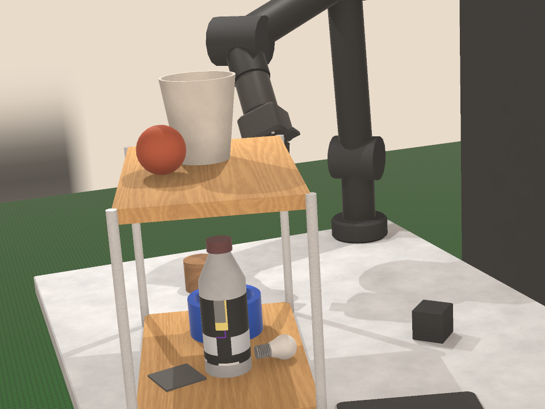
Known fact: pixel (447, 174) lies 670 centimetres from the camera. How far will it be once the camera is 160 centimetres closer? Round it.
510 centimetres
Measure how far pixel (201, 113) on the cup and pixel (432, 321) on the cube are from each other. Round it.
47 centimetres
